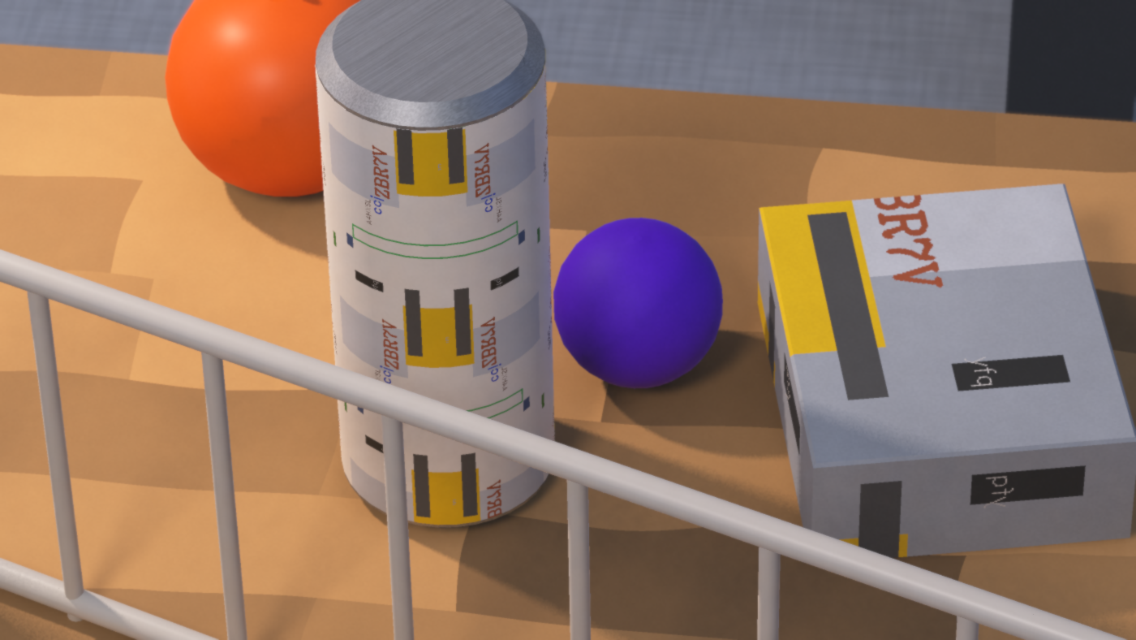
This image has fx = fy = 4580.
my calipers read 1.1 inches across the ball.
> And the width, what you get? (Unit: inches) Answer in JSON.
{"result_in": 1.1}
